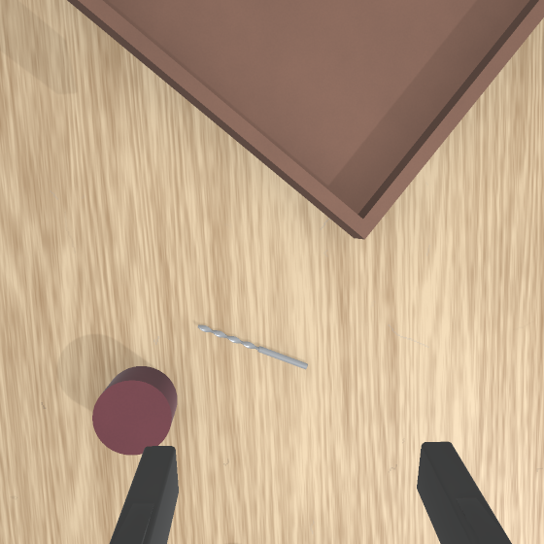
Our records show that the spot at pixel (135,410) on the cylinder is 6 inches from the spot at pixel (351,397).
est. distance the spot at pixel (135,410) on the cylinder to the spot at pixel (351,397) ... 6 inches
